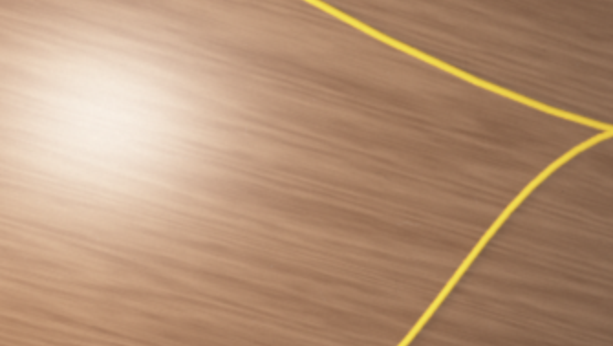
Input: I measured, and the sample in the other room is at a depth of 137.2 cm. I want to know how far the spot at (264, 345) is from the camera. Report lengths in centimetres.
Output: 42
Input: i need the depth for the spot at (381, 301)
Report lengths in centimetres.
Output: 40.4
